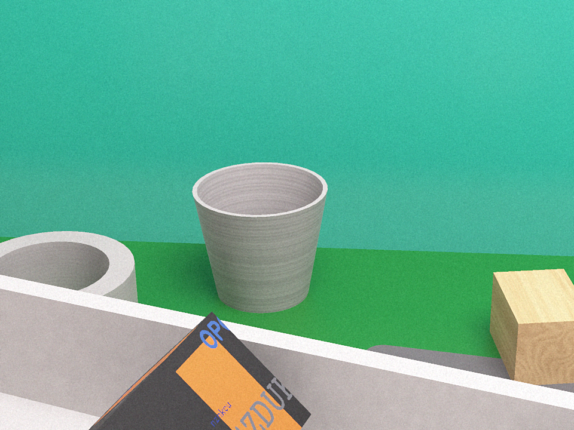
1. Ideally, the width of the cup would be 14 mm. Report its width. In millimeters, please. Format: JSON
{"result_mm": 78}
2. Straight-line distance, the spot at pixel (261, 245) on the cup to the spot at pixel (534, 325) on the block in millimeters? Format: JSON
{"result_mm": 180}
